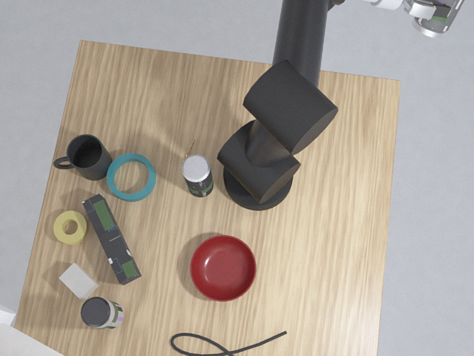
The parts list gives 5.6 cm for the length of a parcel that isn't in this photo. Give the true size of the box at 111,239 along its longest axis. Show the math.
Depth ≈ 123.4 cm
Opposite edges: (91, 197), (131, 280)
Apparent span = √((131 - 91)² + (280 - 197)²) = 92 px
Focal length ≈ 630 px
True span = depth × apparent span / focal length = 123.4 × 92 / 630 = 18.0 cm
